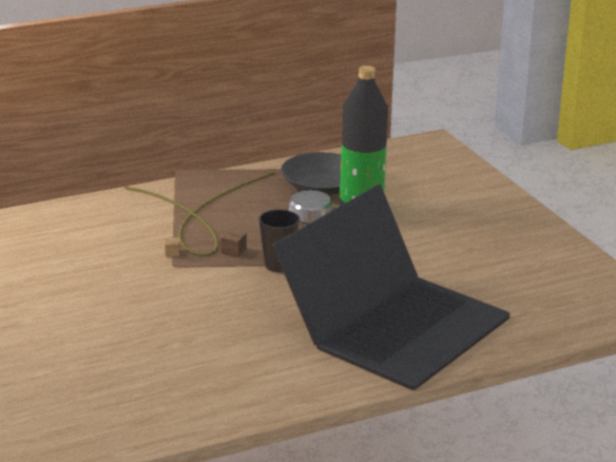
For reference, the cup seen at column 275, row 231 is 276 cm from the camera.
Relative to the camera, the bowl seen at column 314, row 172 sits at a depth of 318 cm.
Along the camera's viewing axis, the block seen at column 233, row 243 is 285 cm out.
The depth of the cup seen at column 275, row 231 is 276 cm.
